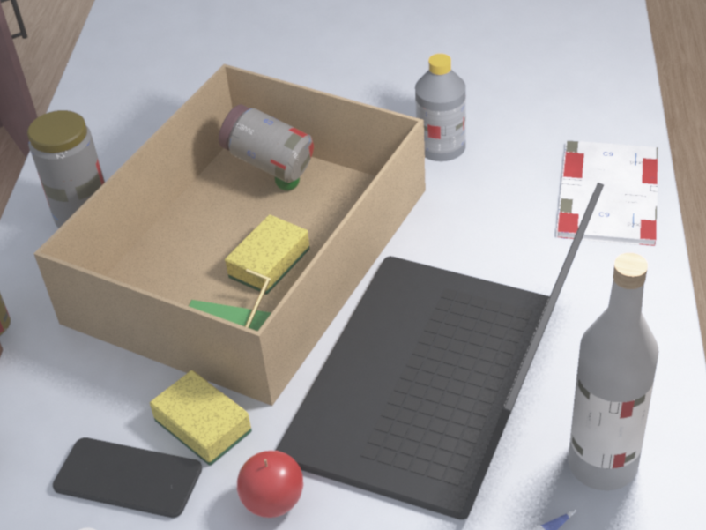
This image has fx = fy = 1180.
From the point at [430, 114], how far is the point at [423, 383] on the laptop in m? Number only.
0.4
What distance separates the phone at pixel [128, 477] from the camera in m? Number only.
1.3
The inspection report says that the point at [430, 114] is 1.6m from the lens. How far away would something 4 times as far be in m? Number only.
6.4
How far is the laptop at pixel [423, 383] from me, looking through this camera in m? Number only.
1.4
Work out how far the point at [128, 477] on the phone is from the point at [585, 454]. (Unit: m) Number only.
0.5
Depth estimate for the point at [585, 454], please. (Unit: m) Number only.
1.2
